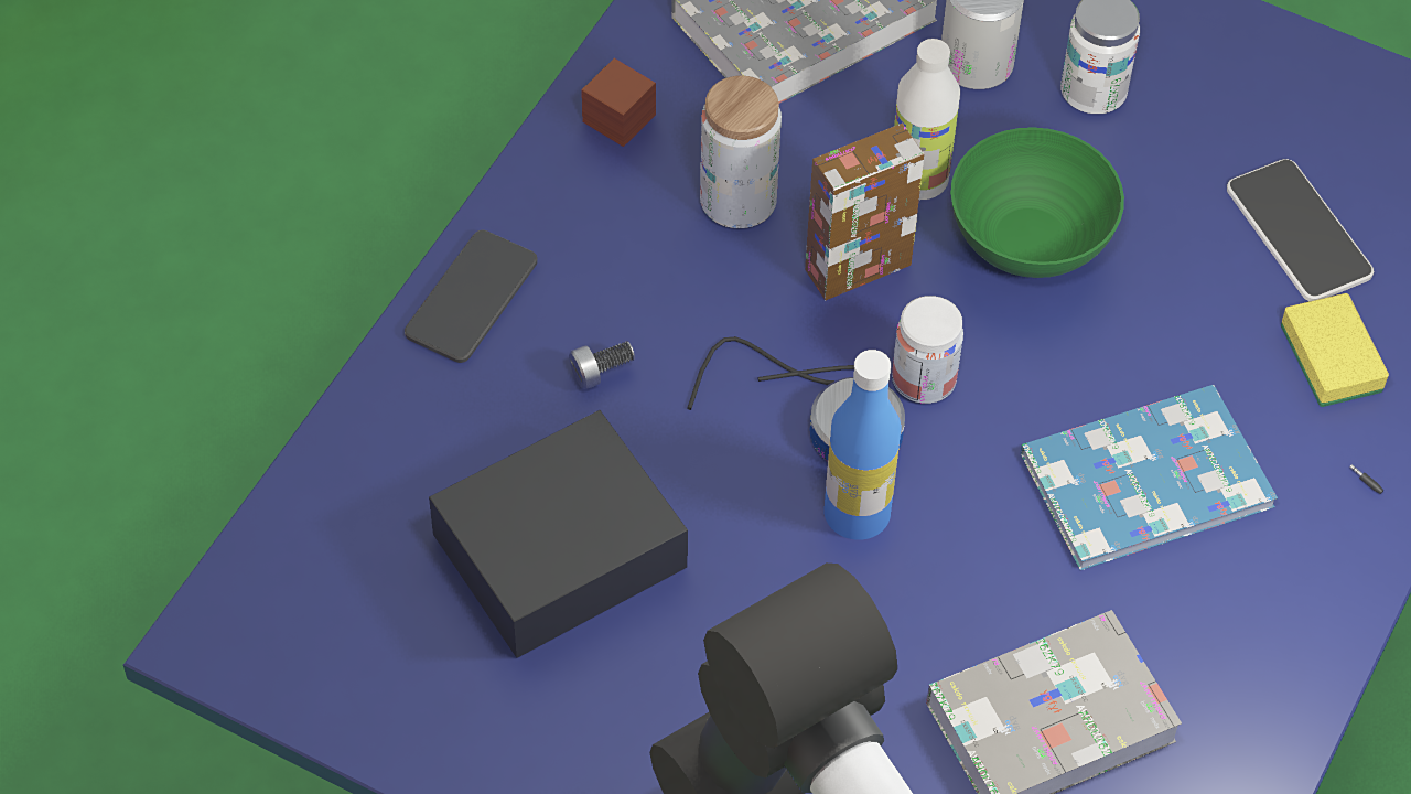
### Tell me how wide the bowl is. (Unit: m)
0.16

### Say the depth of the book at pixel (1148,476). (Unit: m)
2.73

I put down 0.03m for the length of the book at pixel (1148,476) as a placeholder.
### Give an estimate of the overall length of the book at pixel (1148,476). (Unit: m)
0.2

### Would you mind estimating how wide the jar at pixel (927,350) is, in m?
0.06

